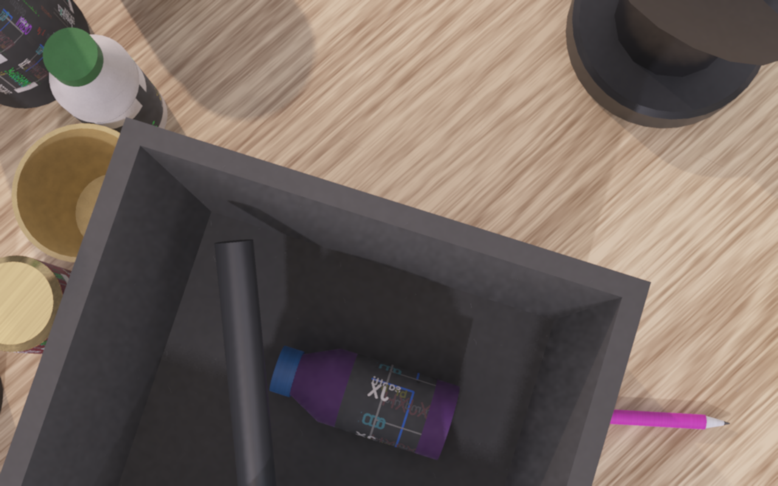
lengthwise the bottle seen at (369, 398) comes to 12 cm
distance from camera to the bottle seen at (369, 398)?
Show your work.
Real size ≈ 12.0 cm (as stated)
Opposite edges: (275, 368), (450, 423)
Apparent size = √((450 - 275)² + (423 - 368)²) = 183 px
Focal length ≈ 1130 px
Distance = focal length · real size / apparent size = 1130 · 12.0 / 183 = 74.1 cm
